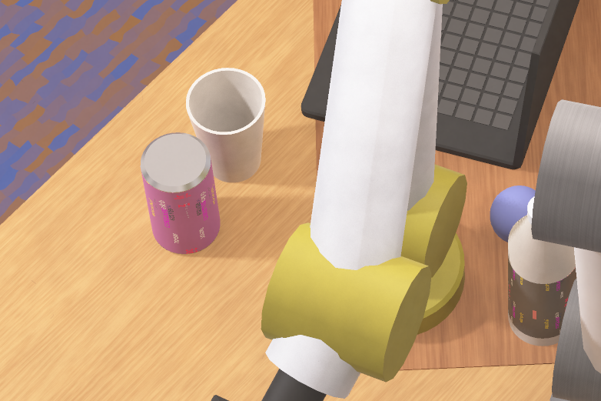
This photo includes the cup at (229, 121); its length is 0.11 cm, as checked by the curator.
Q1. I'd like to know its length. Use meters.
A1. I think there's been a mix-up: it looks like 0.11 m, not 0.11 cm.

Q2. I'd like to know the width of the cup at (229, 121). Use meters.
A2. 0.07 m

